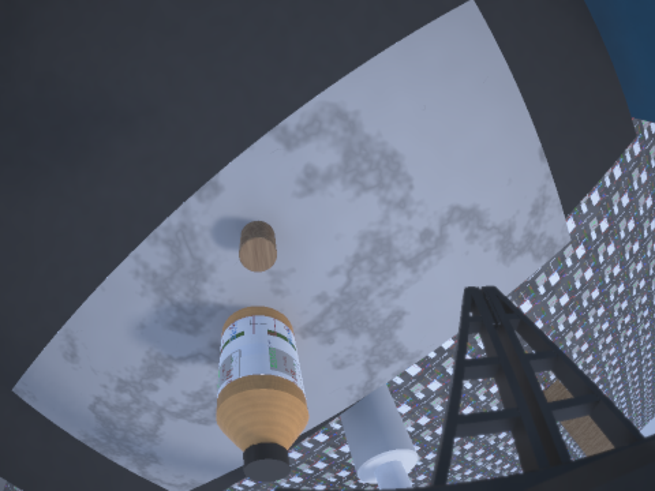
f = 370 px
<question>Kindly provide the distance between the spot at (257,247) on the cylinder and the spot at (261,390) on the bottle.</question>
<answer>about 3.9 inches</answer>
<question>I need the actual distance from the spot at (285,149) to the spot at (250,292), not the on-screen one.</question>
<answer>about 4.9 inches</answer>
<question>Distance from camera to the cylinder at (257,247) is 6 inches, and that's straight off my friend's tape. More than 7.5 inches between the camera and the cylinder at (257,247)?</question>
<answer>no</answer>
